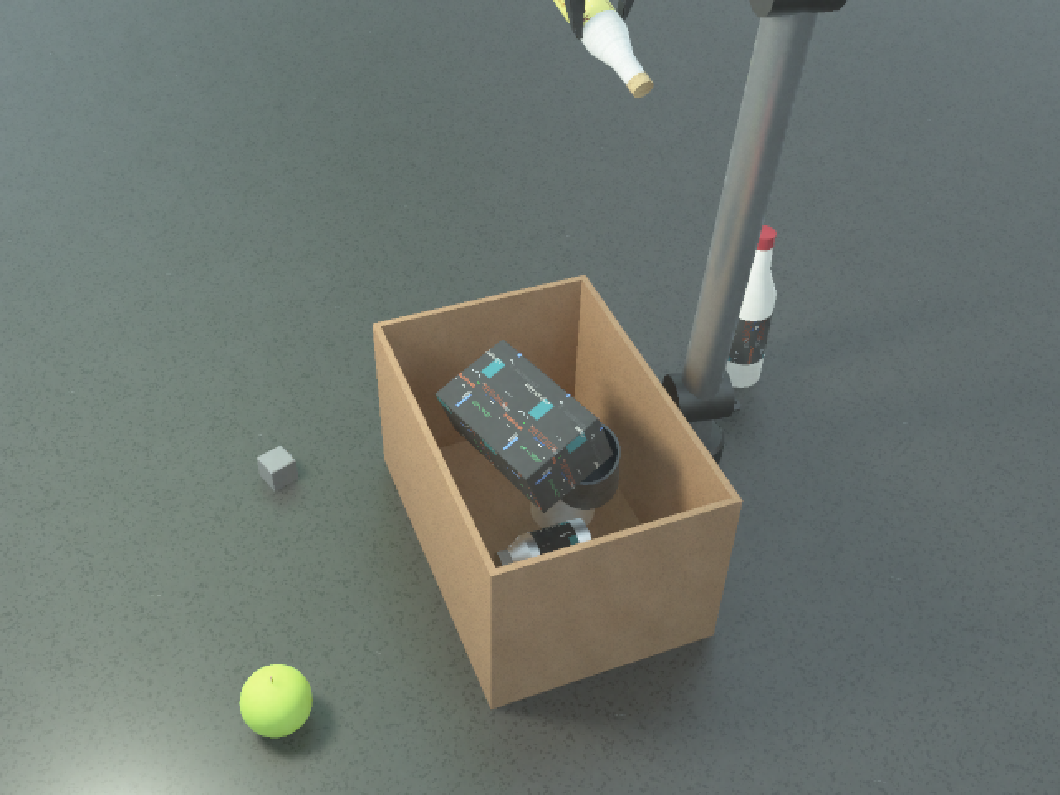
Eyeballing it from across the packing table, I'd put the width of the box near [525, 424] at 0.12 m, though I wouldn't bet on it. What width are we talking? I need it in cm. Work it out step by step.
Distance ≈ 125.4 cm
Endpoints: (488, 461), (559, 386)
Span in the image = √((559 − 488)² + (461 − 386)²) = 103 px
Focal length ≈ 1200 px
True span = distance × span in the image ÷ focal length = 125.4 × 103 ÷ 1200 = 10.8 cm
